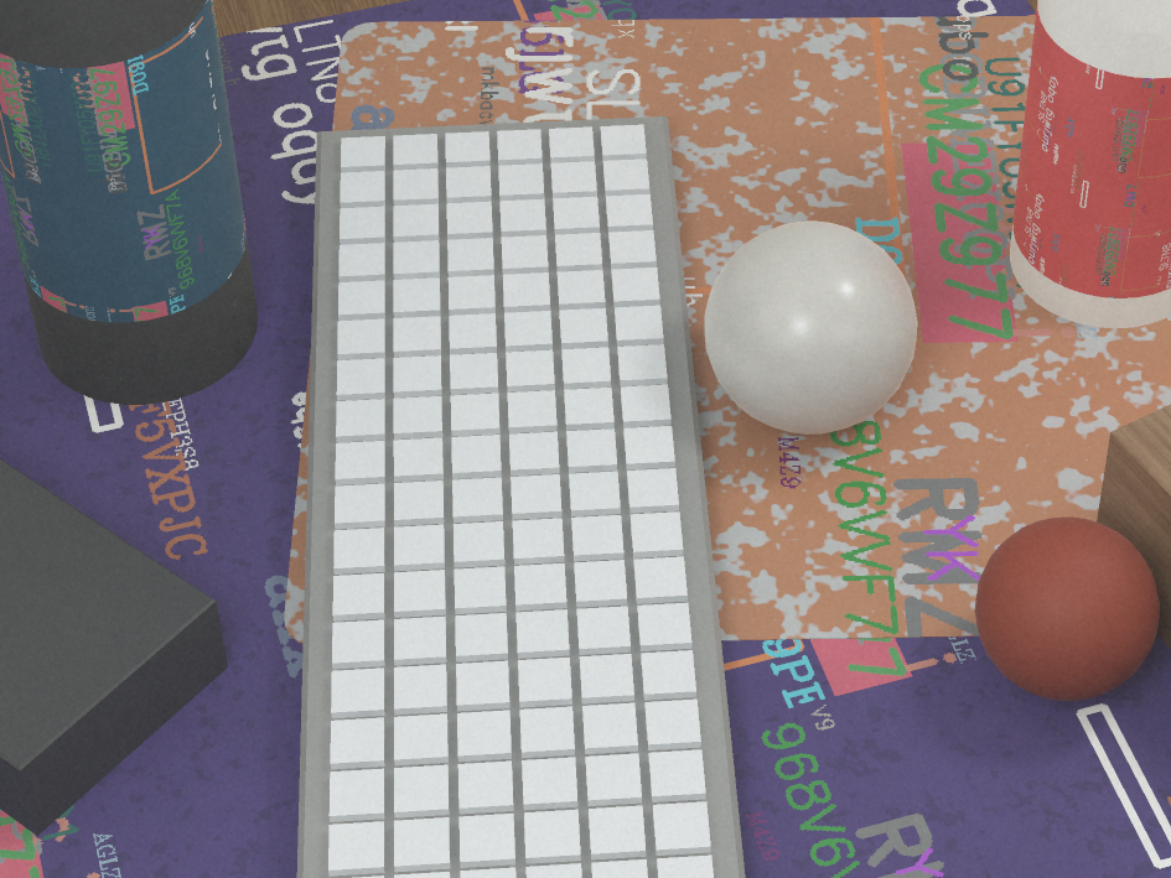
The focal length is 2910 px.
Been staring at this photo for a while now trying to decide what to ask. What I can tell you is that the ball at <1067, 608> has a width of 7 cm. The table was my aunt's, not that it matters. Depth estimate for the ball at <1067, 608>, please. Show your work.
True size ≈ 7.0 cm (from the question)
Edges: (975, 608), (1159, 608)
Size in pixels = 1159 - 975 = 184 px
Distance from the camera = focal length * true size / size in pixels = 2910 * 7.0 / 184 = 110.7 cm
